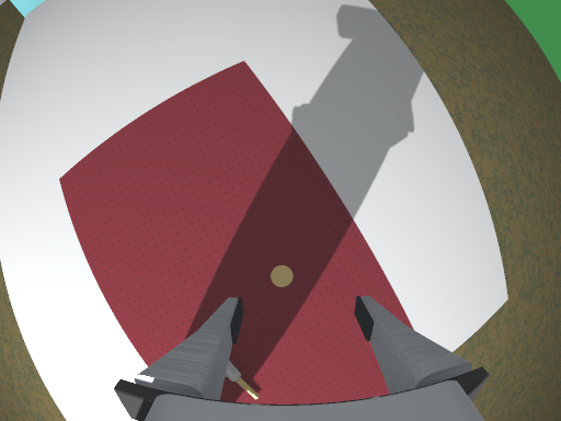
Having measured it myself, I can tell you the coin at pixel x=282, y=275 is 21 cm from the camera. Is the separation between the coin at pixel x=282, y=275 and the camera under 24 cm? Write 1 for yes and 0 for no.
1
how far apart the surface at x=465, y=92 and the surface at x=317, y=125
Around 120 cm
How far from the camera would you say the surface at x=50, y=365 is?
Around 17 cm
